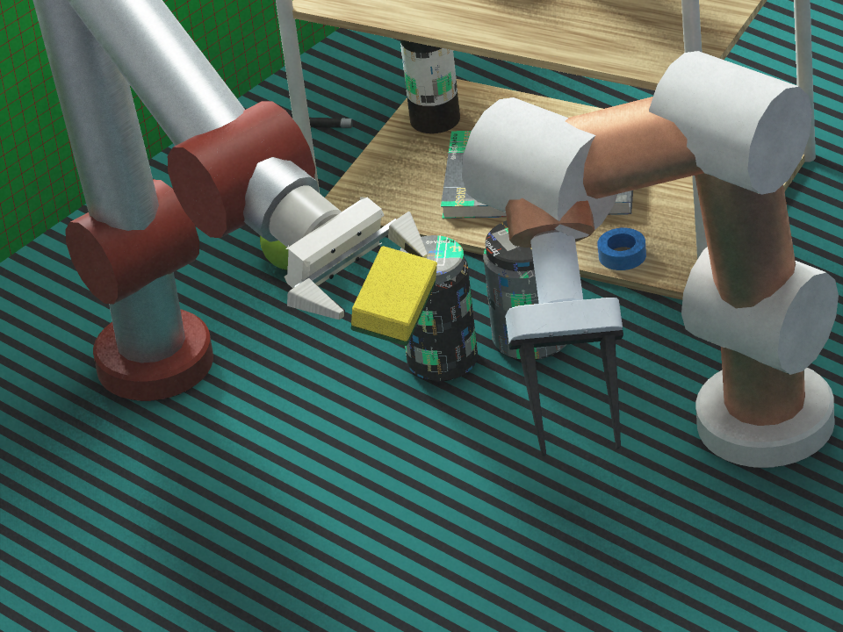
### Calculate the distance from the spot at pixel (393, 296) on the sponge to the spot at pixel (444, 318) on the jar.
0.45 m.

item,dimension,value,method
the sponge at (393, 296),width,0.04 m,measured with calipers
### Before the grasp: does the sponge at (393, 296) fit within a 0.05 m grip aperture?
Yes.

